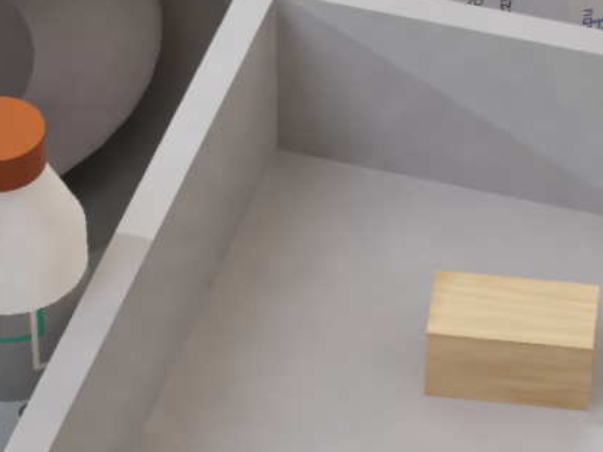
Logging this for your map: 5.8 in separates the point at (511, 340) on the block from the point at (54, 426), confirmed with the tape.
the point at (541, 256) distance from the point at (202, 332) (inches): 4.2
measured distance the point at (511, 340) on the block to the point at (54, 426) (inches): 5.8
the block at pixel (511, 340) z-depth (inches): 40.8
